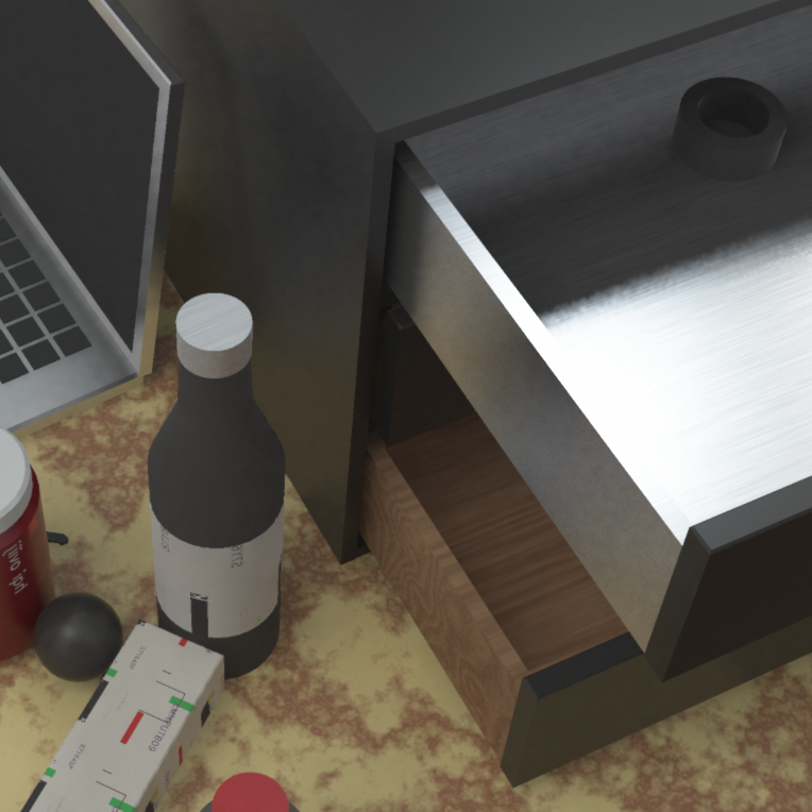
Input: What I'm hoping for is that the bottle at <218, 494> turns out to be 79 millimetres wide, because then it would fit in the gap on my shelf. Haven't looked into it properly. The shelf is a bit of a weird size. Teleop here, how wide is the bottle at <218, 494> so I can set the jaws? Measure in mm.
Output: 58 millimetres
